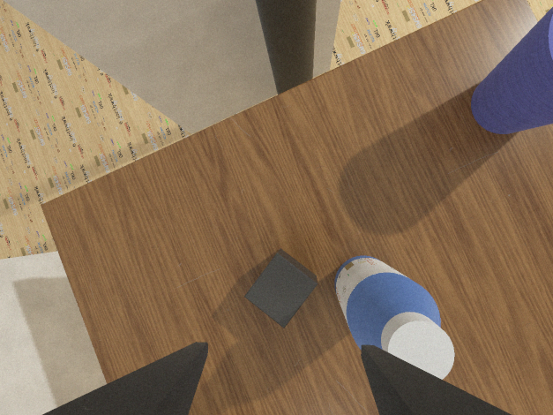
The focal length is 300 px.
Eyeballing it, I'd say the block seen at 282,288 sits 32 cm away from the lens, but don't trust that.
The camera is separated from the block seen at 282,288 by 24.9 cm.
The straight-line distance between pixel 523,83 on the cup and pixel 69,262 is 41.8 cm.
